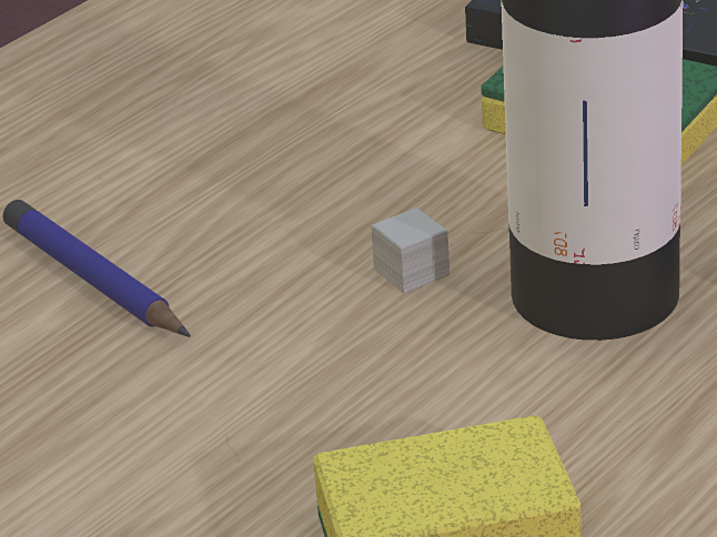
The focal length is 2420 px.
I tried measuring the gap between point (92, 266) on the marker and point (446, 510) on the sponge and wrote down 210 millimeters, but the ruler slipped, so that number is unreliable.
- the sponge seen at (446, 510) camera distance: 920 millimeters
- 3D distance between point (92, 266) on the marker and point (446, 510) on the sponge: 265 millimeters
